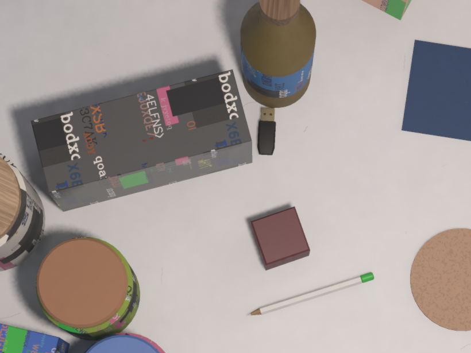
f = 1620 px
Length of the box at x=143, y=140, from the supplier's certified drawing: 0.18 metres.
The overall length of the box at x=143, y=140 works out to 0.18 metres.
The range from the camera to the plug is 1.5 metres.
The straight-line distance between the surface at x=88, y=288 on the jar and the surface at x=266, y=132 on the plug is 0.24 metres.
